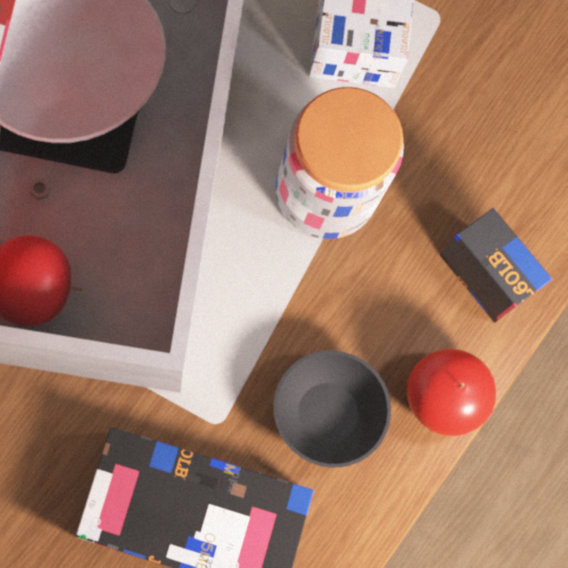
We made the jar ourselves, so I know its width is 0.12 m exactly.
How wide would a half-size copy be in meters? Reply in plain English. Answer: That would be 0.06 m.
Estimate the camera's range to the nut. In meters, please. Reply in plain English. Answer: The camera is 1.641 m from the nut.
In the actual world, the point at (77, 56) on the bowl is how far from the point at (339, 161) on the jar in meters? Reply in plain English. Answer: It comes to 0.393 m.
